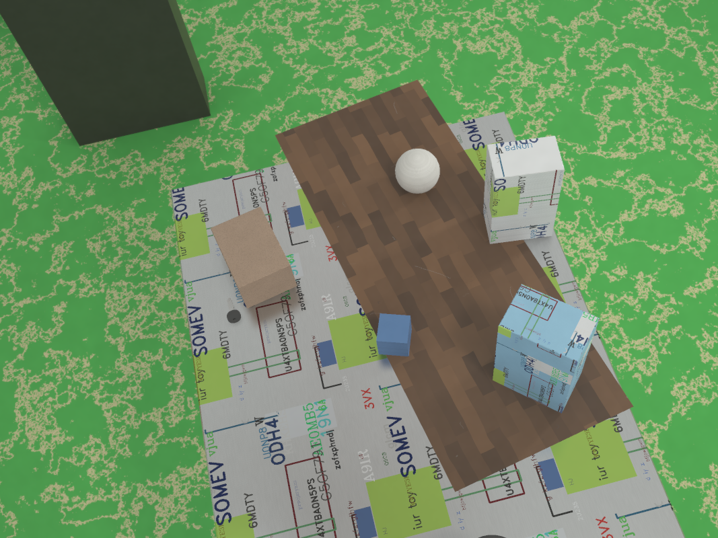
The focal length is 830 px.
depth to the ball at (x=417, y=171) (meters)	1.201
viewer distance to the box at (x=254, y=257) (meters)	1.153
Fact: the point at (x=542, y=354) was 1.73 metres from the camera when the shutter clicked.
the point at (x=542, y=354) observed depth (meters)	1.73
